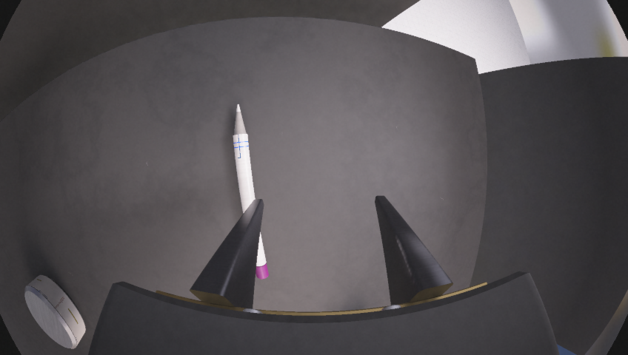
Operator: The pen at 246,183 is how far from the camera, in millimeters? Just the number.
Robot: 133
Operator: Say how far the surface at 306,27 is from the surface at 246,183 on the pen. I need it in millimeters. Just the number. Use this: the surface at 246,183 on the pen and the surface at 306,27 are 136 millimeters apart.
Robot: 136
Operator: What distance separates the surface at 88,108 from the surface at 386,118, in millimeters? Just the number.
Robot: 266
